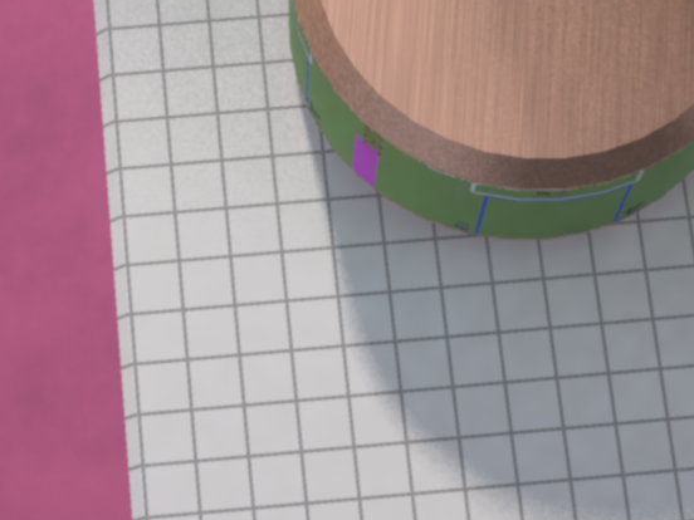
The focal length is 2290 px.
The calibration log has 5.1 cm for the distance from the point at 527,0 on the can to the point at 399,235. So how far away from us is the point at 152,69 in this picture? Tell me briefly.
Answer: Depth: 42.6 cm.
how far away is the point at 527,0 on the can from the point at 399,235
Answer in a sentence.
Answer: No need to estimate: it's 5.1 cm.
